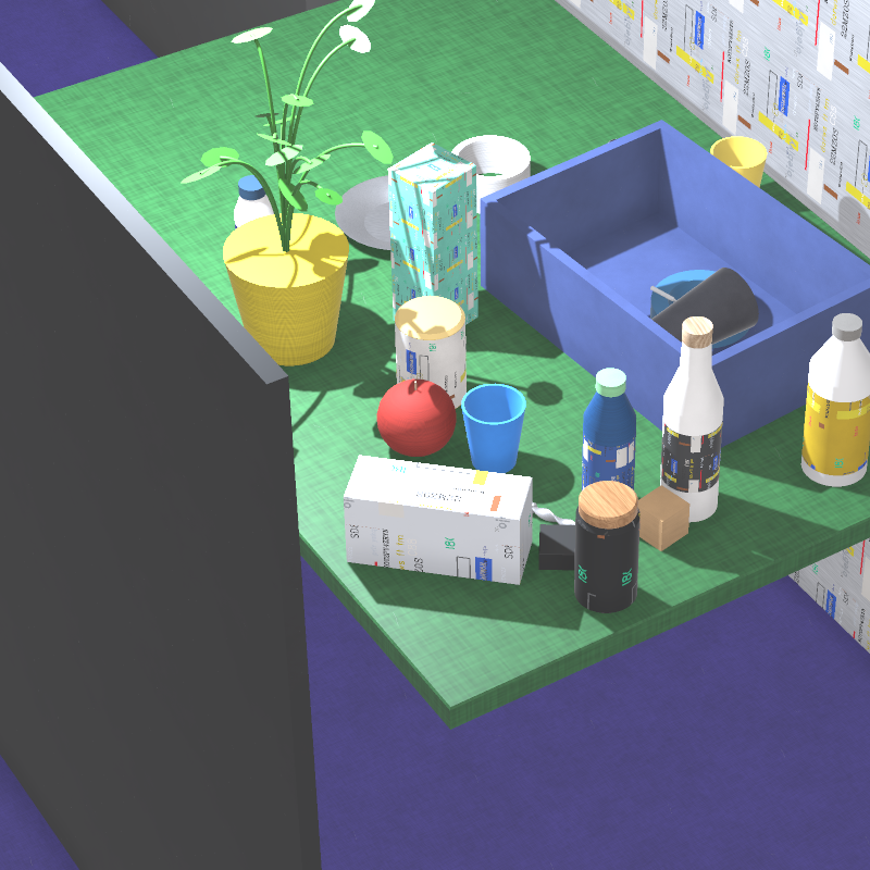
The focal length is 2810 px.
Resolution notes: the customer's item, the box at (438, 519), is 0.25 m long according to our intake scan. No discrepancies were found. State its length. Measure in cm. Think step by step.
Physical size = 25.0 cm (your figure)
So the length is 25.0 cm.
